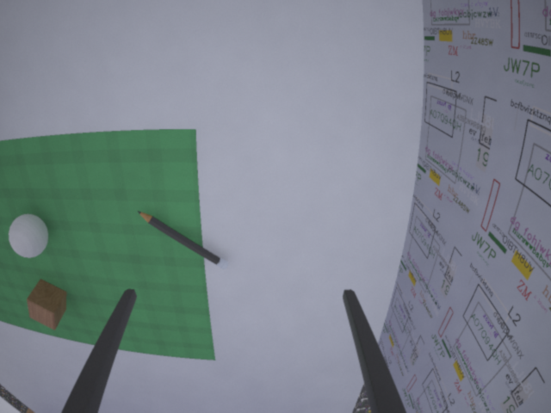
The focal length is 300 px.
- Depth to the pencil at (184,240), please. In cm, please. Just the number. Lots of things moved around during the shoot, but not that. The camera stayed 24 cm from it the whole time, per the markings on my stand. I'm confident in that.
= 24
